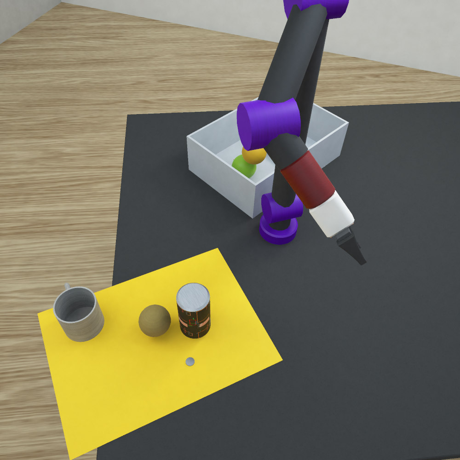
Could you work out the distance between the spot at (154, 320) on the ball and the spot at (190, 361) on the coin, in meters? Approx. 0.111 meters
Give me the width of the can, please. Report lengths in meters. Approx. 0.062 meters
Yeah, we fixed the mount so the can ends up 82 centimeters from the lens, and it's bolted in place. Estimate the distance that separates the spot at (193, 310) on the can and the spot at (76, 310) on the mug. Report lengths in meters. Approx. 0.295 meters
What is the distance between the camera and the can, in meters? 0.82 meters
